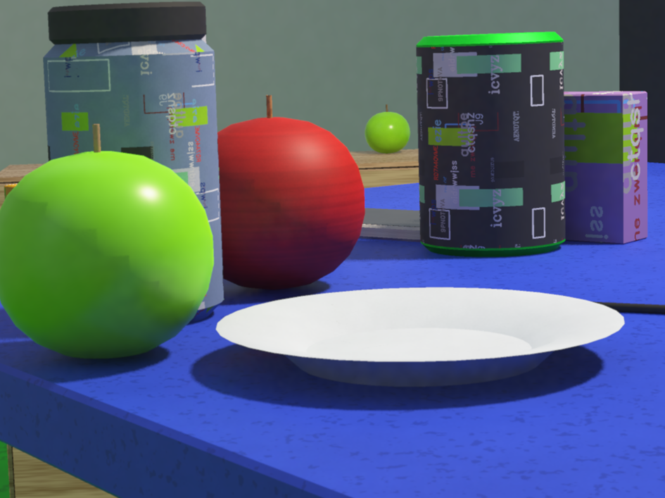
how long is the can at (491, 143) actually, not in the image approximately 10.9 cm
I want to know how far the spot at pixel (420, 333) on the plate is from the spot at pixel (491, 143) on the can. approximately 22.5 cm
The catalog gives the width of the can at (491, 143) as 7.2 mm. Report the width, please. I think there's been a mix-up: it looks like 7.2 cm, not 7.2 mm.
